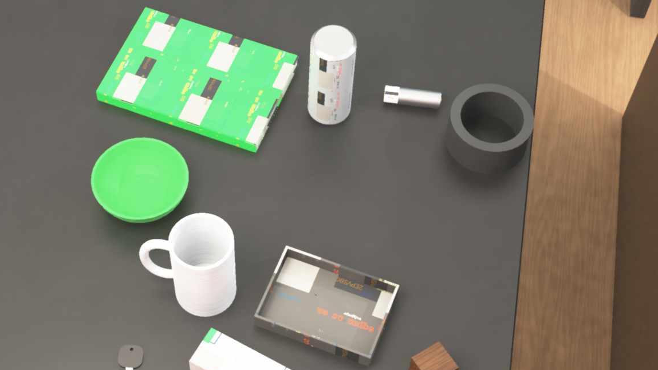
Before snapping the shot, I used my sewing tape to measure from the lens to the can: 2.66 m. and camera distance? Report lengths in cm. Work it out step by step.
Depth = 266.0 cm (given)
Answer: 266.0 cm
